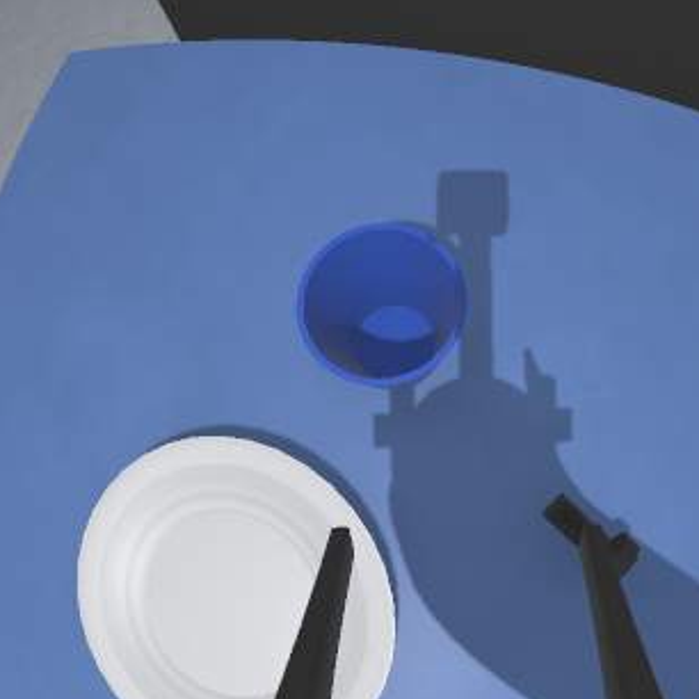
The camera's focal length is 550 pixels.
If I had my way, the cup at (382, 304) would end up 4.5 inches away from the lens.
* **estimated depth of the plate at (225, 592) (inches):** 10.9
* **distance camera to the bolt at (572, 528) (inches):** 9.5
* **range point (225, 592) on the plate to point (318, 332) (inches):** 6.1
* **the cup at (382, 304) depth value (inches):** 11.6
